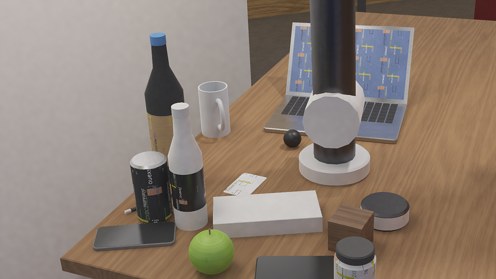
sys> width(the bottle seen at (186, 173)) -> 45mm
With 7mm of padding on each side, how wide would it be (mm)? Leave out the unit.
59
